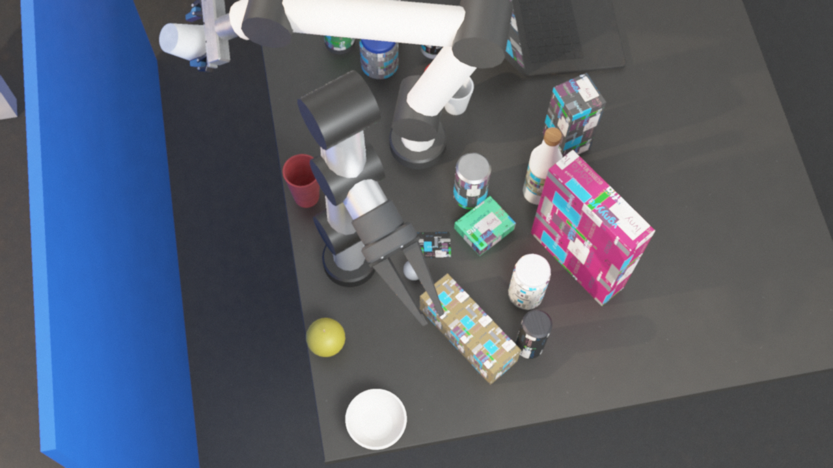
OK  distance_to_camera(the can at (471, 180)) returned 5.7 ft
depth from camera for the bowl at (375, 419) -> 5.5 ft
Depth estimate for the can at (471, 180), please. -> 5.7 ft
